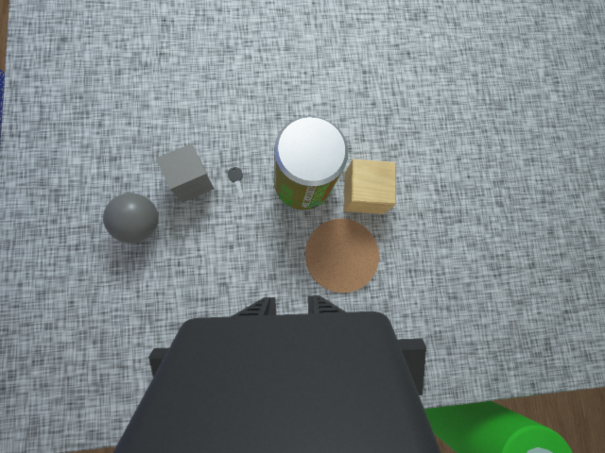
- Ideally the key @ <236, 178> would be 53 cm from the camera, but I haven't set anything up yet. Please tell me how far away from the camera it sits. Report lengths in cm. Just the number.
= 46
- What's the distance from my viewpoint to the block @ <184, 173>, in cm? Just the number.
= 40
